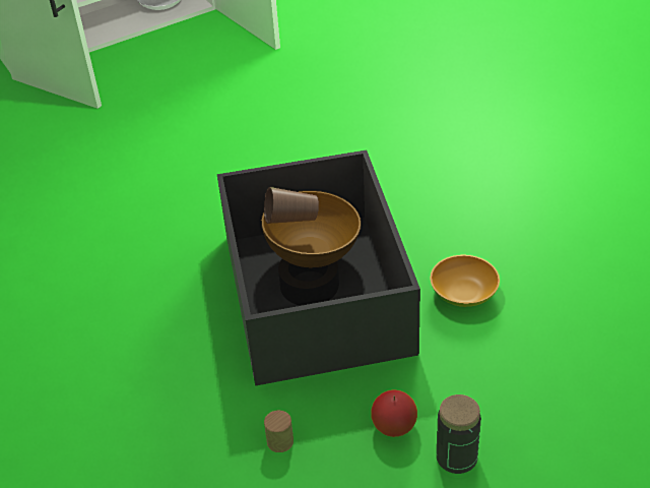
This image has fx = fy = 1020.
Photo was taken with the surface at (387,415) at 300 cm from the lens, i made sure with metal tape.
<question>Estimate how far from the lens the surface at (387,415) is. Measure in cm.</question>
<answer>300 cm</answer>
